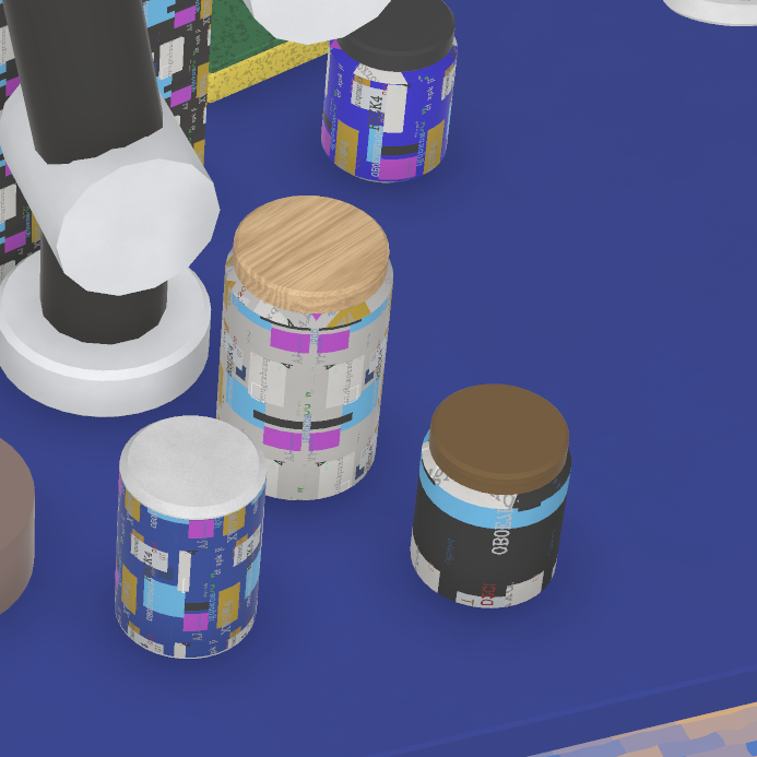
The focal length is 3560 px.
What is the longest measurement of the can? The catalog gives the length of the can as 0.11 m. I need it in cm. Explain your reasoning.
Real size ≈ 11.0 cm (from the question)
There's nothing to calculate: the length is 11.0 cm.
